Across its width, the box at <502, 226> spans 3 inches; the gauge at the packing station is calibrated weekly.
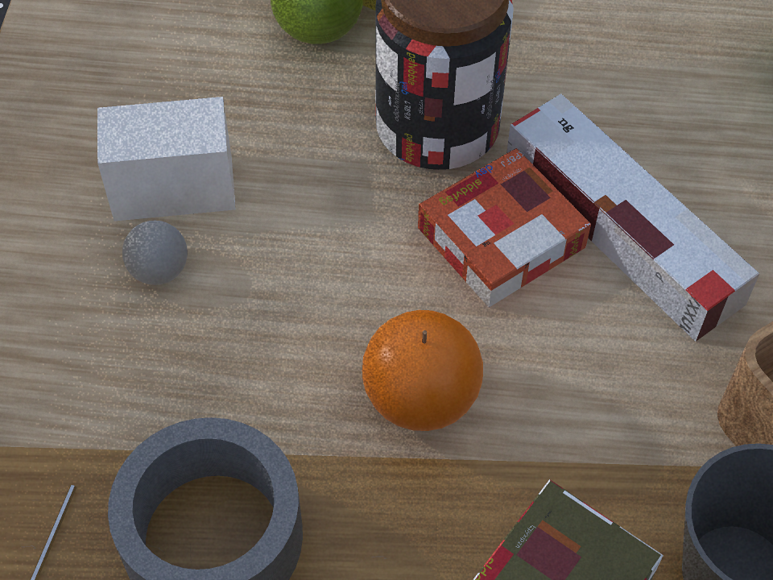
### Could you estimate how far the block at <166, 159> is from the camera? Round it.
~29 inches

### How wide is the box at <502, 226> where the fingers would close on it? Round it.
3 inches

